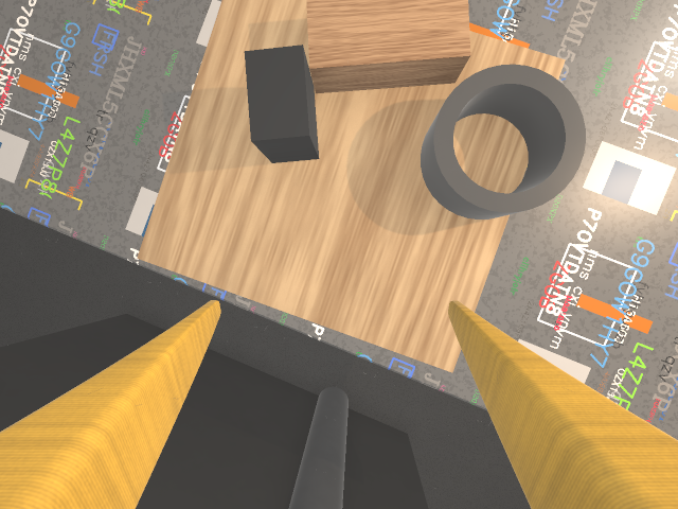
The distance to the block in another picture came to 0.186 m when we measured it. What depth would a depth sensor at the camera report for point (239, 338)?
roughly 0.941 m
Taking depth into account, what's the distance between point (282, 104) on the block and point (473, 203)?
roughly 0.15 m
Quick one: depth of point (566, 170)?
roughly 0.22 m
